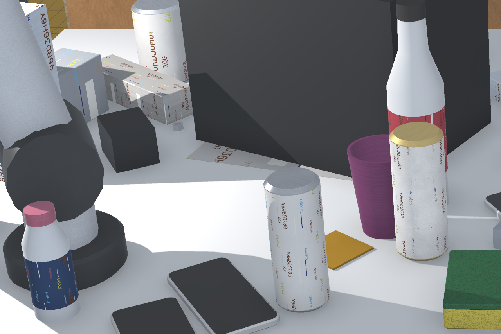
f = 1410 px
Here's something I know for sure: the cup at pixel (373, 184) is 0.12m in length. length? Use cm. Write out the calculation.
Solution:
True size ≈ 12.0 cm, as given
So the length is 12.0 cm.
